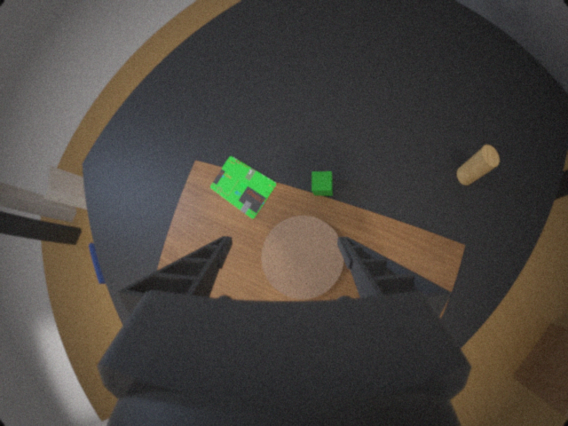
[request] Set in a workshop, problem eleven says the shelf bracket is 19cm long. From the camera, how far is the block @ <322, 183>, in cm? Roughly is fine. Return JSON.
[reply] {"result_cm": 23}
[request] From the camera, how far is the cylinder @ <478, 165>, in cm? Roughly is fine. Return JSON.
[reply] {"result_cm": 16}
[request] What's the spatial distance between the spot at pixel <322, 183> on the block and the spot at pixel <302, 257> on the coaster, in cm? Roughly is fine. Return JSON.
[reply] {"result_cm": 9}
